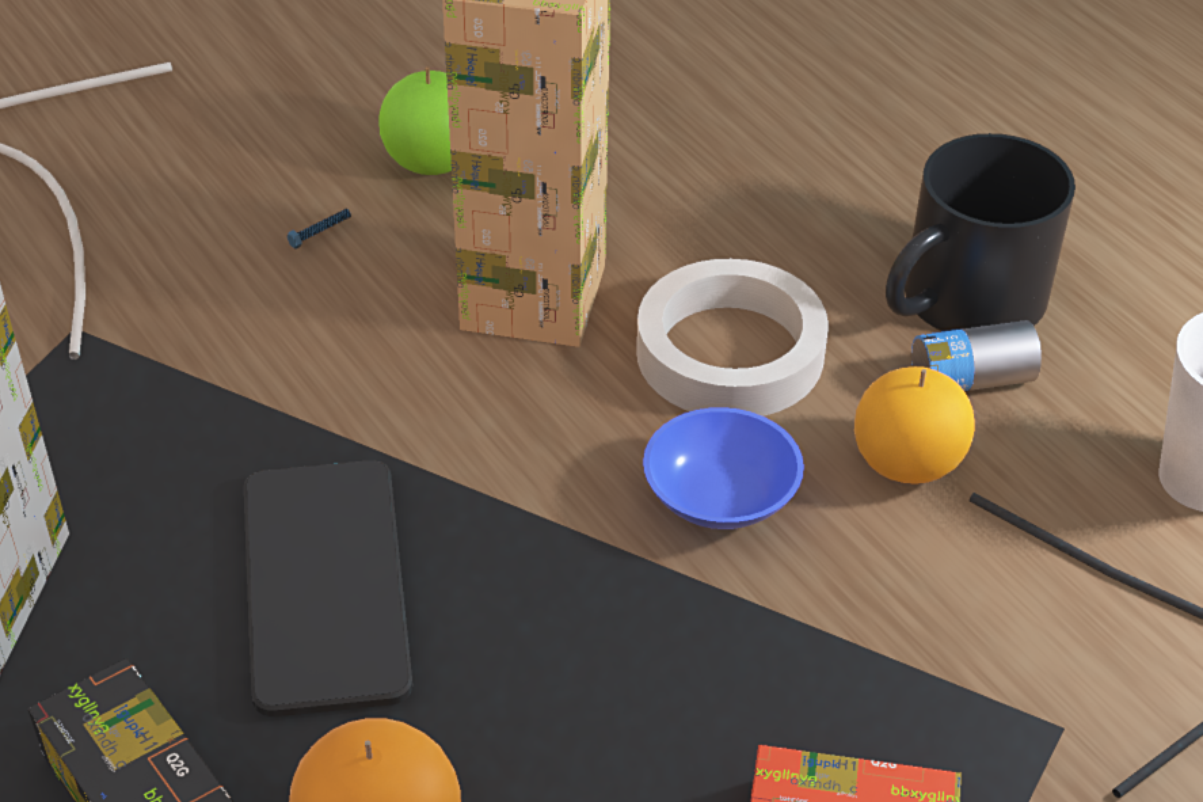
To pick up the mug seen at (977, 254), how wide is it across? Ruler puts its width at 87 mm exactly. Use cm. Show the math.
Actual size ≈ 8.7 cm (from the question)
No estimate is needed, so the answer is 8.7 cm.
